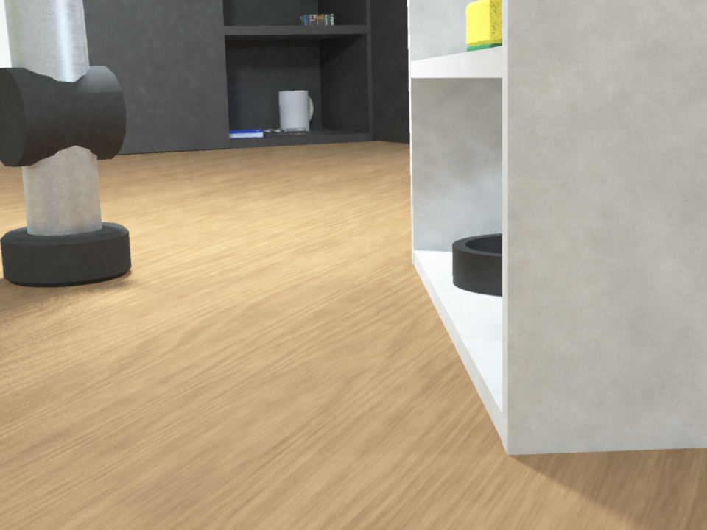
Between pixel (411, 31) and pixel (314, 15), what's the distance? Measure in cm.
152.2 cm.

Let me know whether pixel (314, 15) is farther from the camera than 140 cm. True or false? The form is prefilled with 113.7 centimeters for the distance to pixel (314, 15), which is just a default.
True.

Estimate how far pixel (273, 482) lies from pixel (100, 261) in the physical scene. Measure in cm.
40.2 cm.

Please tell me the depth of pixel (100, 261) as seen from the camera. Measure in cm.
72.2 cm.

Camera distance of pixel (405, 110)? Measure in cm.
206.7 cm.

